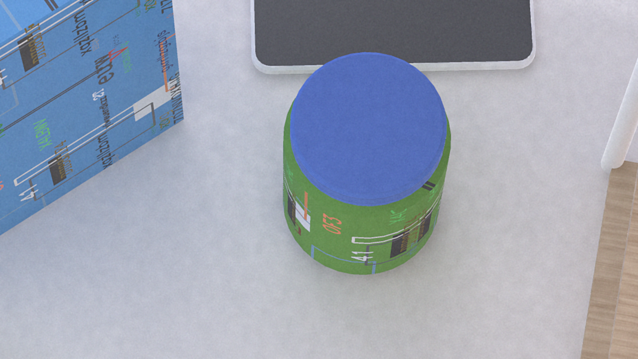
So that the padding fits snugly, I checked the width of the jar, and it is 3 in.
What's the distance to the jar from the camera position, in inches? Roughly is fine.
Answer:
~44 in
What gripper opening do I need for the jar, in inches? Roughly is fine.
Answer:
3 in
